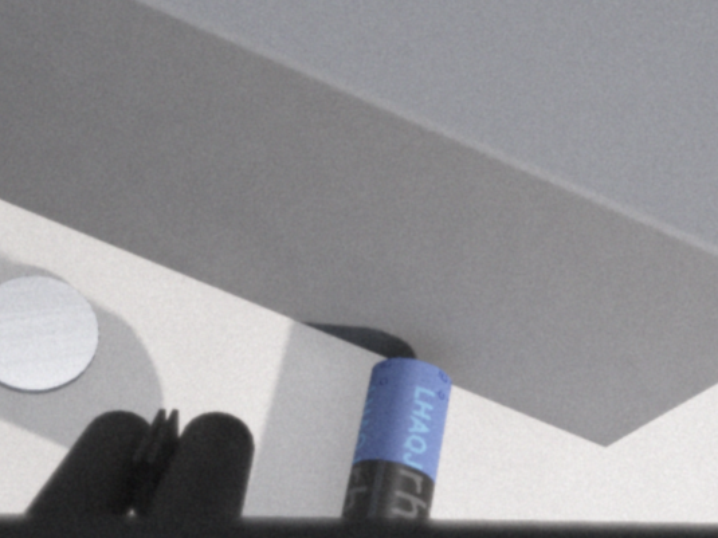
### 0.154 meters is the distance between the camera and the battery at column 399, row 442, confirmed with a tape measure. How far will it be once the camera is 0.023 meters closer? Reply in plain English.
Going by the figure you gave, it's 0.131 meters.

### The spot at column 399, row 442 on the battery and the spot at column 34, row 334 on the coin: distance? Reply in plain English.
The straight-line distance between the spot at column 399, row 442 on the battery and the spot at column 34, row 334 on the coin is 0.059 meters.

